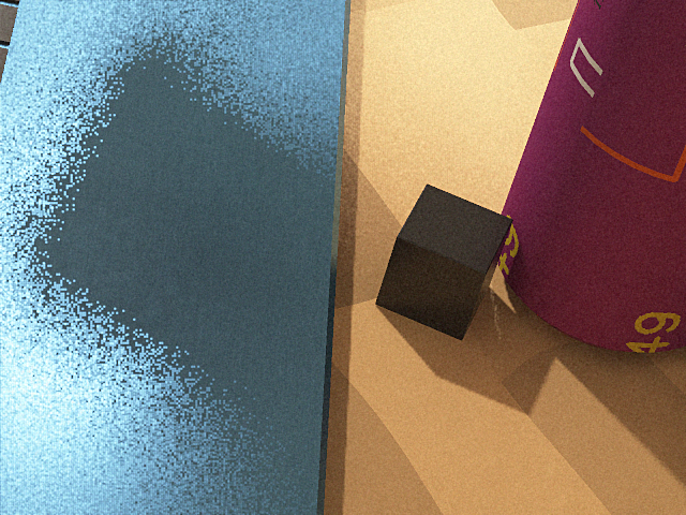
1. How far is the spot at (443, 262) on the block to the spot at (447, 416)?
0.039 m.
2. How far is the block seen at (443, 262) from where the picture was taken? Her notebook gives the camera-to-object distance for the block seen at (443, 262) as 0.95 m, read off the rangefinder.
0.95 m.
